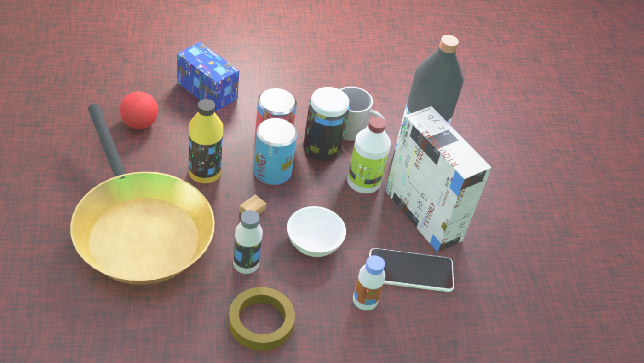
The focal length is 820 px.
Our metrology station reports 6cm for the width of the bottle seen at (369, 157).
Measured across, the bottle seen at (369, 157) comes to 6cm.
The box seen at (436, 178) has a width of 17cm.
